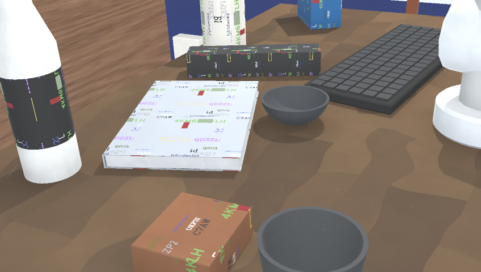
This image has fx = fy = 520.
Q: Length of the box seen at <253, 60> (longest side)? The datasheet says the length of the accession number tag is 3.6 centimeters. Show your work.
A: Distance from the camera ≈ 78.3 cm
Edges: (186, 62), (320, 59)
Size in pixels = sqrt((320 - 186)^2 + (62 - 59)^2) = 134 px
Actual size = distance from the camera * size in pixels / focal length = 78.3 * 134 / 520 = 20.2 cm
